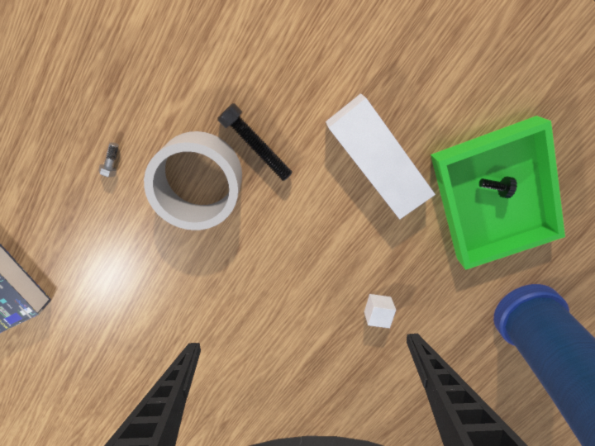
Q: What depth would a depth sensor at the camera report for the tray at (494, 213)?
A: Depth: 49.4 centimetres.
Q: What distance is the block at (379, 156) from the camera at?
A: Around 43.2 centimetres.
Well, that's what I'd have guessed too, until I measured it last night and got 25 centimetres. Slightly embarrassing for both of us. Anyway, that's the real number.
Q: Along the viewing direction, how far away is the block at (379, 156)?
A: It's 25 centimetres away.
